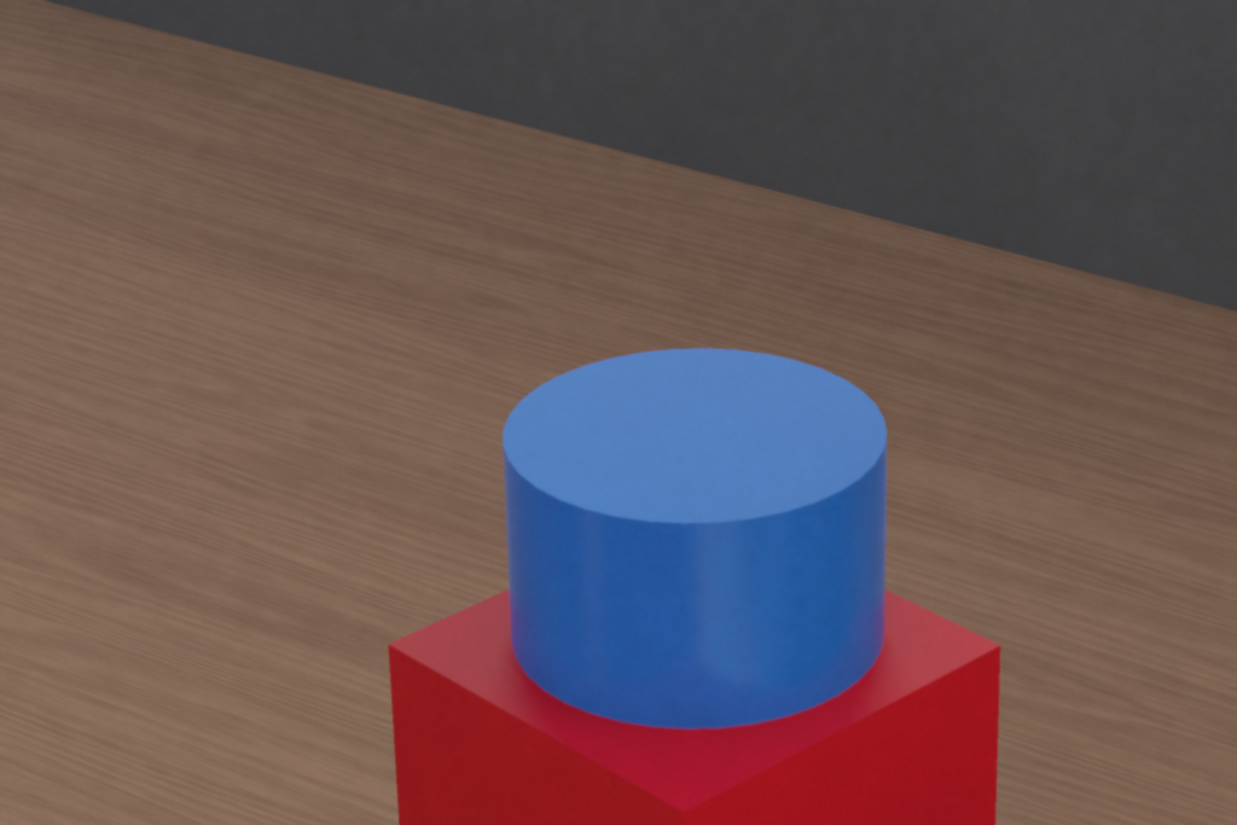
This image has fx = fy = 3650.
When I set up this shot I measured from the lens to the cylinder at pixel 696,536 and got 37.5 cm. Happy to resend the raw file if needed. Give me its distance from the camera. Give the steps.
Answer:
Depth ≈ 37.5 cm, as given
There's nothing to calculate: the depth is 37.5 cm.
